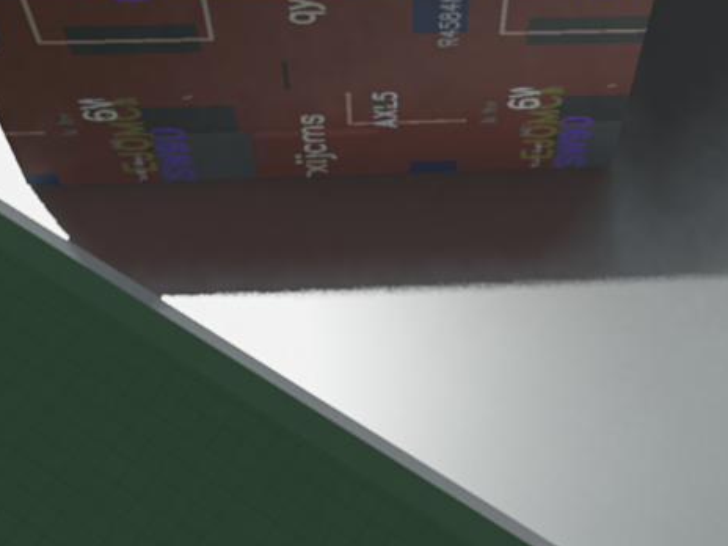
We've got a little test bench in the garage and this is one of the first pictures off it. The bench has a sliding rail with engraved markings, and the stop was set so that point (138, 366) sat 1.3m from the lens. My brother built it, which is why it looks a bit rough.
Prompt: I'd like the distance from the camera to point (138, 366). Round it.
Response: That's given as 1.3m.

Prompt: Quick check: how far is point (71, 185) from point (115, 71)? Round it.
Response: I get 0.05m.

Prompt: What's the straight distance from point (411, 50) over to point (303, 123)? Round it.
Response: It comes to 0.03m.

